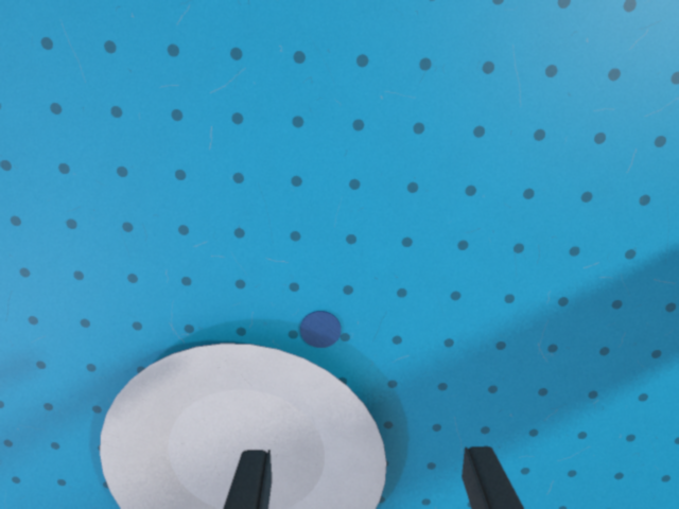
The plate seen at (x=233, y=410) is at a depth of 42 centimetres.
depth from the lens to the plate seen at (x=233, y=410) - 42 centimetres
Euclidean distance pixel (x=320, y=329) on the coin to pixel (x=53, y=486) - 28 centimetres
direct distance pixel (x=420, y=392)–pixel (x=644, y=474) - 21 centimetres
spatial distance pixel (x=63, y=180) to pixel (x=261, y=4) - 18 centimetres
